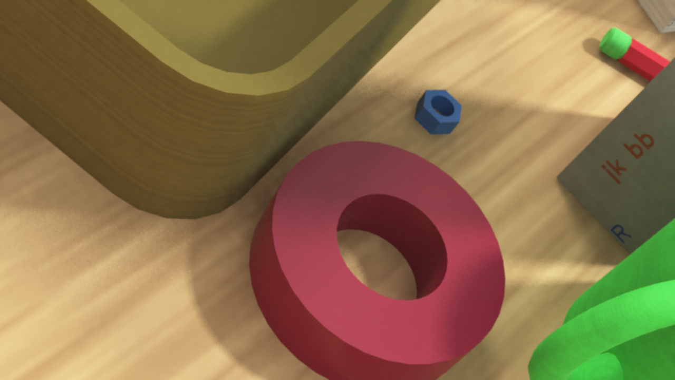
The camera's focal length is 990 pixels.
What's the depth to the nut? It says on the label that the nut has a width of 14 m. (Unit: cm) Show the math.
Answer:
14 m can't be right, so I'll go by the picture.
Physical size ≈ 1.4 cm
Opposite edges: (421, 97), (454, 127)
Apparent size = √((454 − 421)² + (127 − 97)²) = 45 px
Distance = focal length × physical size ÷ apparent size = 990 × 1.4 ÷ 45 = 30.8 cm
